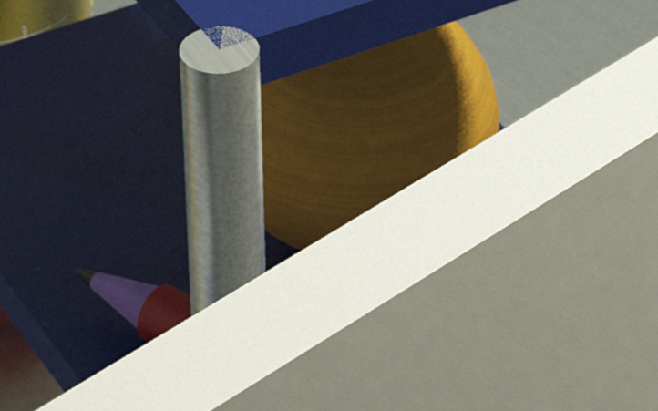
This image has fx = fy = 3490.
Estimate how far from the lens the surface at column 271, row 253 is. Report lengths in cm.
The depth is 97.8 cm.

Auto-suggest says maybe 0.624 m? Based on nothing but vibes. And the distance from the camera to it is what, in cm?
97.8 cm or so.

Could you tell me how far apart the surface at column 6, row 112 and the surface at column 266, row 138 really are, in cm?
12.3 cm

